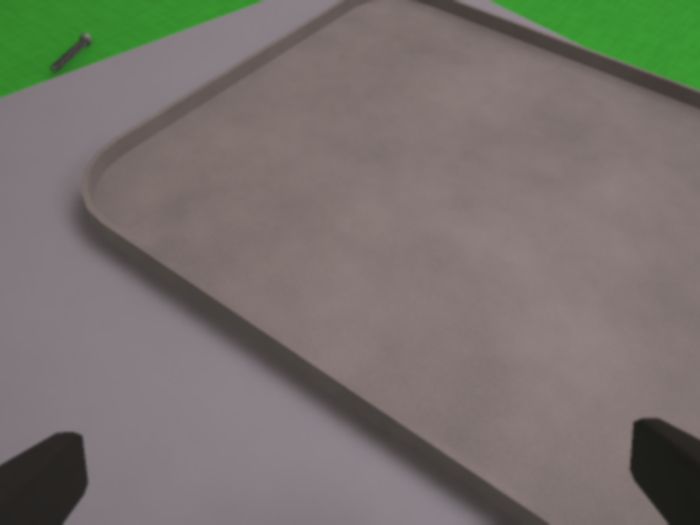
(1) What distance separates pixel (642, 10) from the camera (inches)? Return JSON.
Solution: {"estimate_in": 14.2}
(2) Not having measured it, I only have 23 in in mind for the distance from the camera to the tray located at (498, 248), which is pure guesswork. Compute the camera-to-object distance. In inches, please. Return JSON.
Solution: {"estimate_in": 8.6}
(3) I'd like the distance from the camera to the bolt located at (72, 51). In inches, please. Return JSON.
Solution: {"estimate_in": 11.4}
